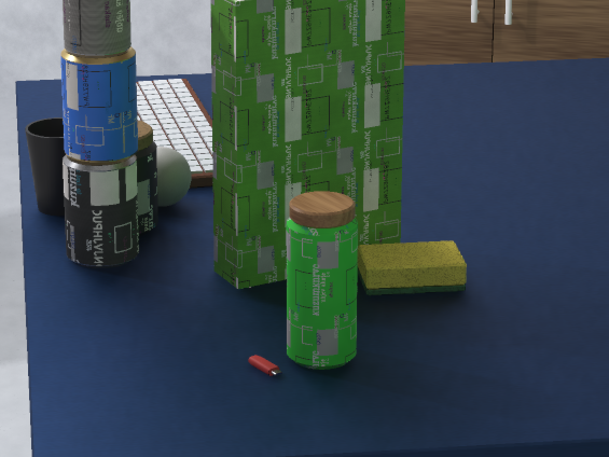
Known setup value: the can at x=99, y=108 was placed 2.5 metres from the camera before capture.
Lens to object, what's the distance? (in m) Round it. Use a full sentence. The camera is separated from the can at x=99, y=108 by 2.5 metres.
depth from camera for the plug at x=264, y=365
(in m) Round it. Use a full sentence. The plug at x=264, y=365 has a depth from the camera of 2.3 metres.
